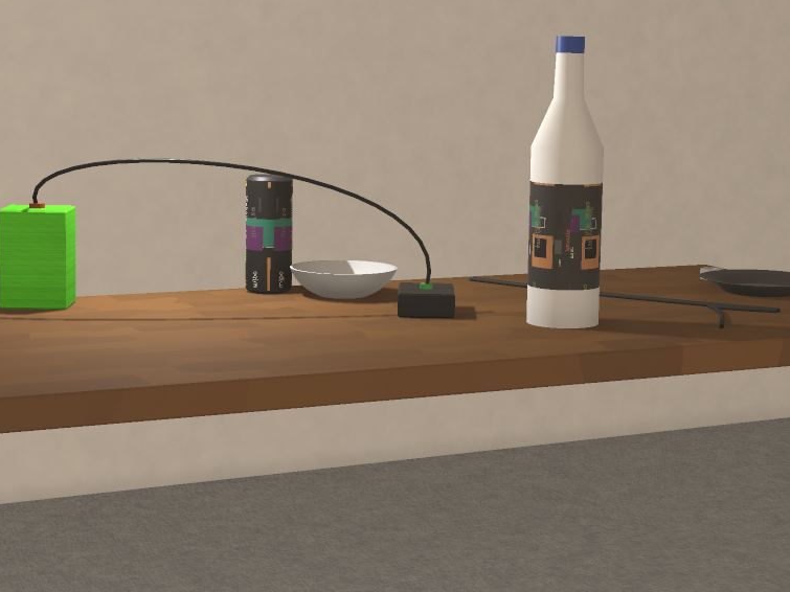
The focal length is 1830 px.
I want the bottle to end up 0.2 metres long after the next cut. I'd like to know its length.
Approx. 0.3 metres.
